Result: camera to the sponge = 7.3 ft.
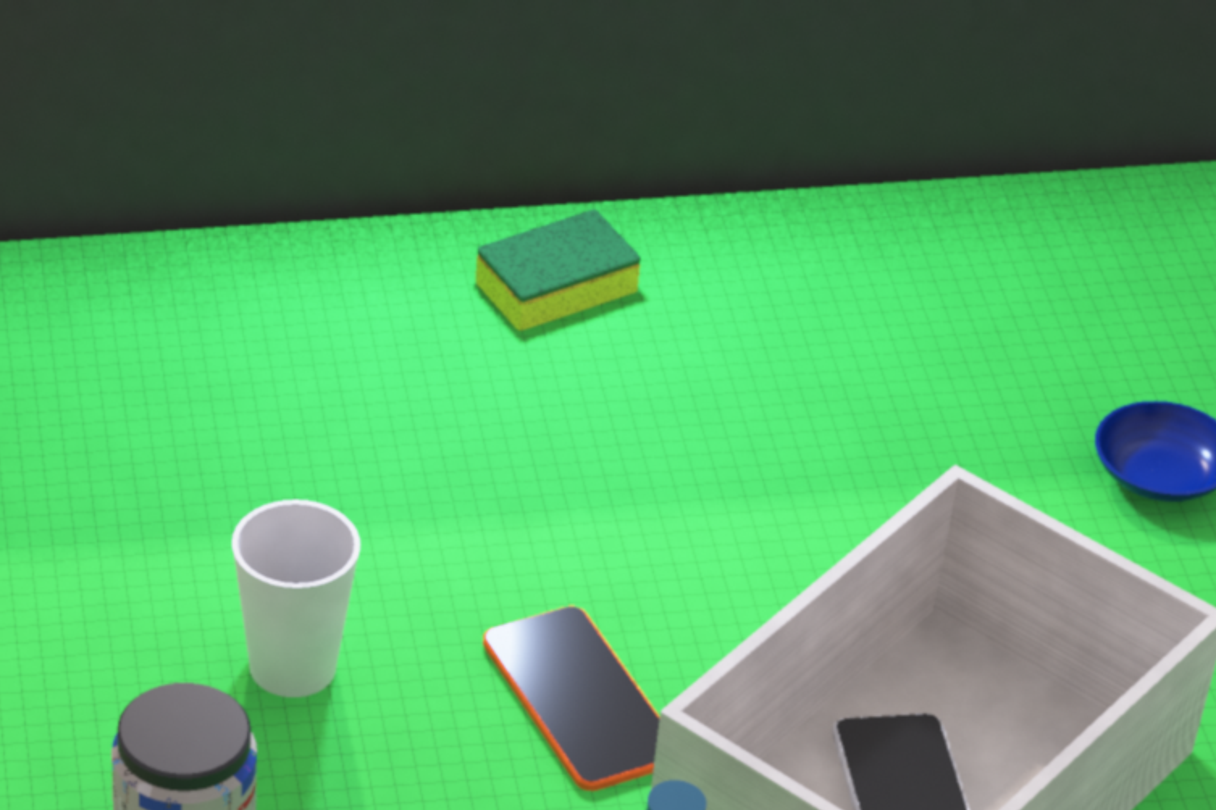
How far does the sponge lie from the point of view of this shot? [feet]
No need to estimate: it's 7.3 ft.
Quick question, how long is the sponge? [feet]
0.3 ft end to end.
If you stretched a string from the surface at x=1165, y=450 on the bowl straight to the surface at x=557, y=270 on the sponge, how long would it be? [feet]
I get 1.2 ft.
